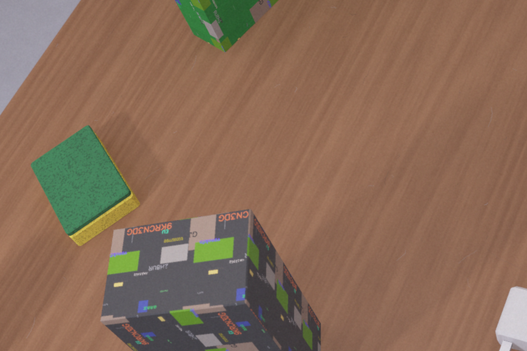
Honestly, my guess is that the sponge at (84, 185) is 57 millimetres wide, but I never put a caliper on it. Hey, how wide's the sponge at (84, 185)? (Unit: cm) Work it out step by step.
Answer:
Distance ≈ 76.4 cm
Edges: (51, 205), (115, 165)
Size in pixels = √((115 − 51)² + (205 − 165)²) = 75 px
Focal length ≈ 830 px
Actual size = distance × size in pixels / focal length = 76.4 × 75 / 830 = 6.9 cm
